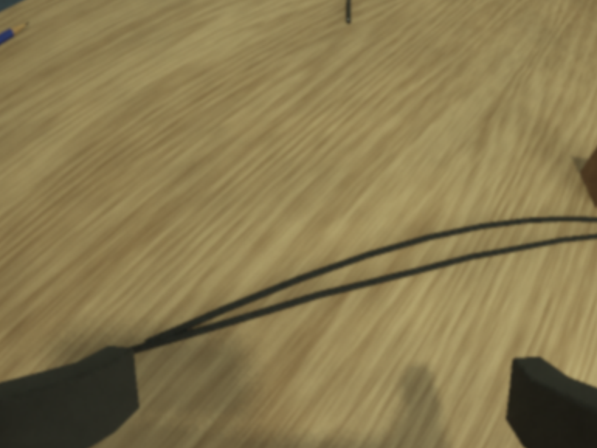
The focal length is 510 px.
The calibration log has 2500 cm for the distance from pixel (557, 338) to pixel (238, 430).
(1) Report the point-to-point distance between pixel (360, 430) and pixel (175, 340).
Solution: 7.4 cm
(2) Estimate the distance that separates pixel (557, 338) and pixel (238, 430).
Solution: 2500 cm can't be right. It looks like about 14.1 cm.
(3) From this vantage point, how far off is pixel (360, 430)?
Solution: 17 cm
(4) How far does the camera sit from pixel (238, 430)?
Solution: 16.6 cm
